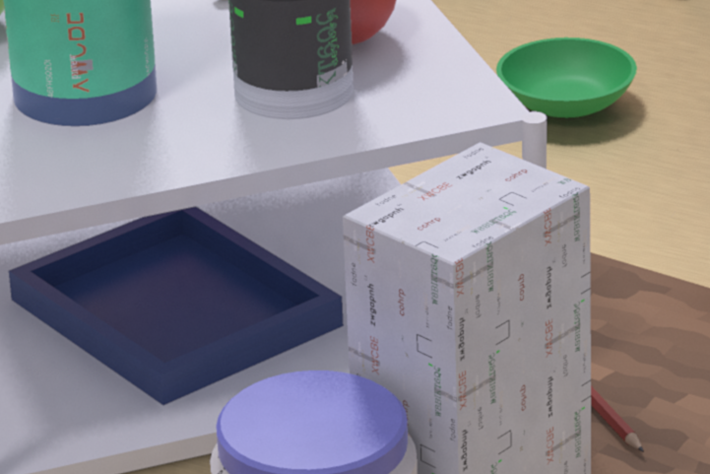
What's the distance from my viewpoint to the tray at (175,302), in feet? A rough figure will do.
Seen from the camera, the tray at (175,302) lies at a depth of 6 feet.
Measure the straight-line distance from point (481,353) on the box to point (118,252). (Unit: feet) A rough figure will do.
Measured point to point, point (481,353) on the box and point (118,252) are 1 foot apart.
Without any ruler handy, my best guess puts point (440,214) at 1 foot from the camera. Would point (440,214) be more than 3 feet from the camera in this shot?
yes
